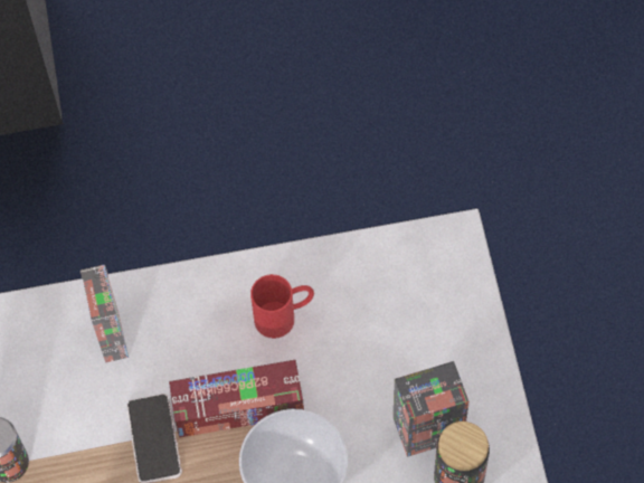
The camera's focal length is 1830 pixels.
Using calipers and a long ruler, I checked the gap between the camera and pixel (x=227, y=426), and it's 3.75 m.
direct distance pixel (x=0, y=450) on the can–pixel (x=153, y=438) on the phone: 0.33 m
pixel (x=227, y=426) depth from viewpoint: 3.75 m
